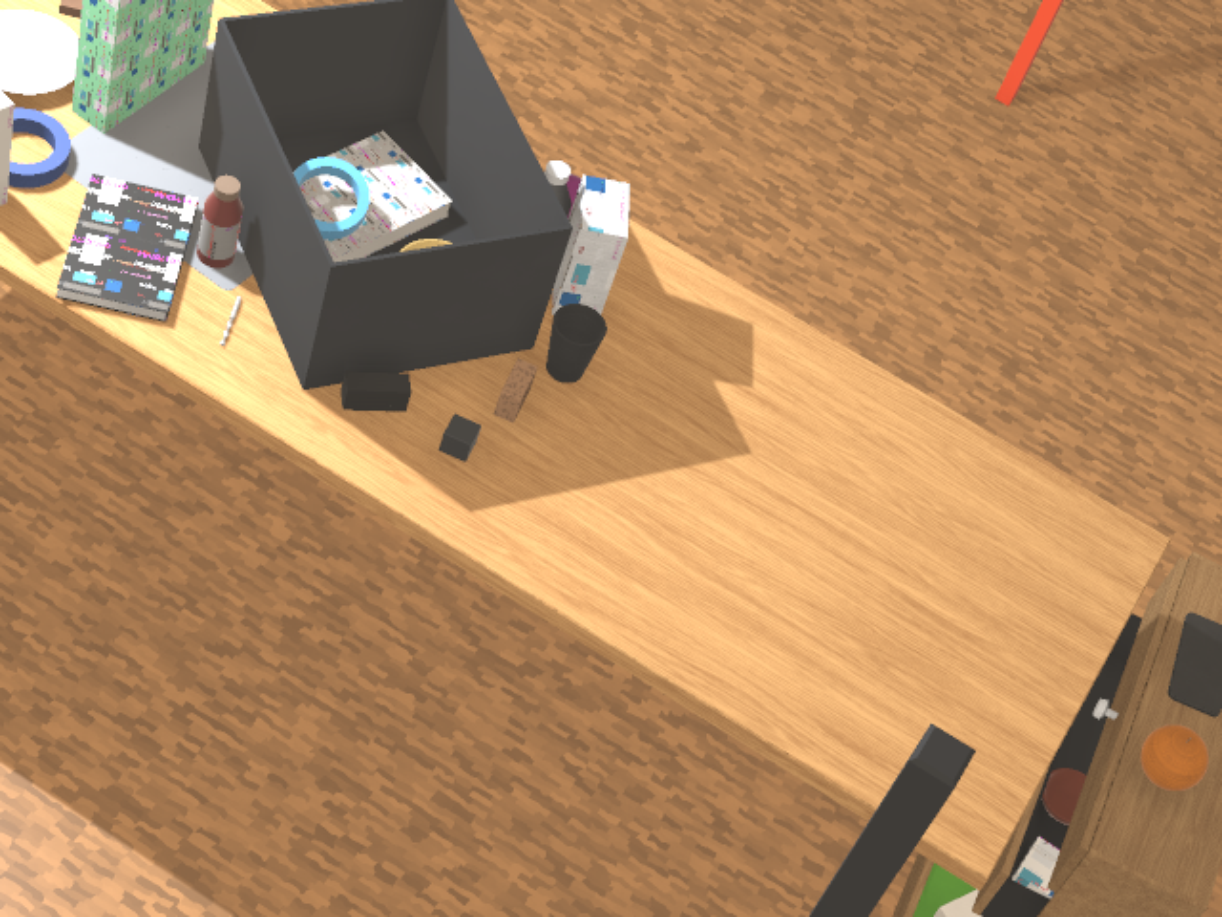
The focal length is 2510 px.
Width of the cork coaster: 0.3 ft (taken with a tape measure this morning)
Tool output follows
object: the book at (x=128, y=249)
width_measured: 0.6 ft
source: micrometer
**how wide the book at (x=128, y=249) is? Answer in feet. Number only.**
0.6

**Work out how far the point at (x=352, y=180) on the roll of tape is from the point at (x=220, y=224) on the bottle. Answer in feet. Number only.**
0.9

